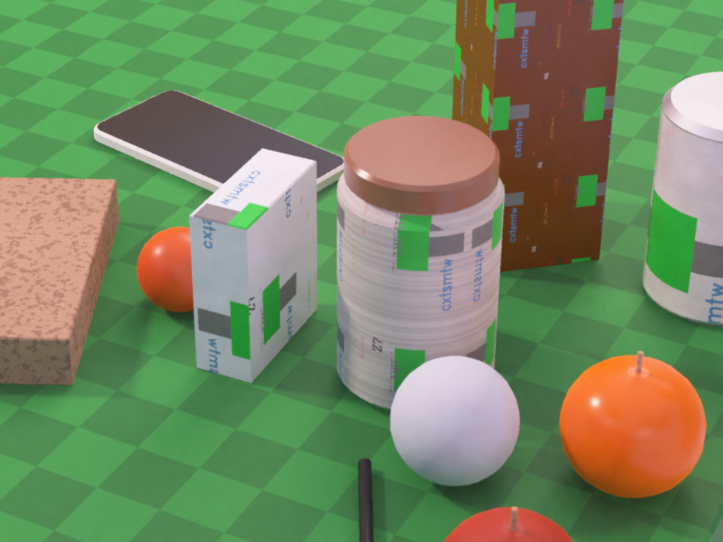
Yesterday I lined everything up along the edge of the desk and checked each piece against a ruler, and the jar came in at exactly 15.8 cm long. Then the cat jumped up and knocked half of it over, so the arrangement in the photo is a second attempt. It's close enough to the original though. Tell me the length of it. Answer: 15.8 cm
